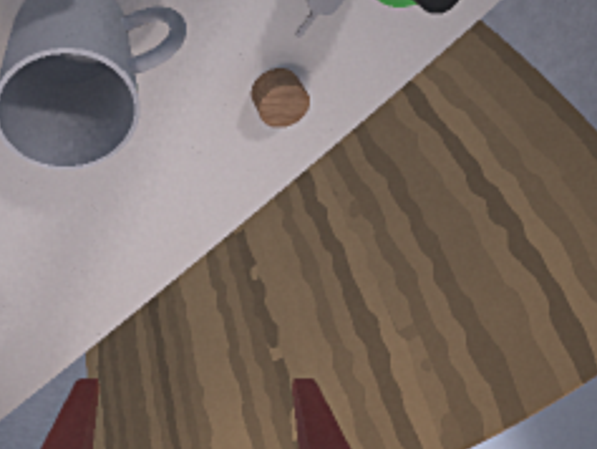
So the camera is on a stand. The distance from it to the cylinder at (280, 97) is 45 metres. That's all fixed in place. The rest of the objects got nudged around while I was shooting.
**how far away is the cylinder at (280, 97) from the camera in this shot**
45 metres can't be right. It looks like about 0.365 metres.

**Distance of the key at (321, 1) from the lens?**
0.337 metres

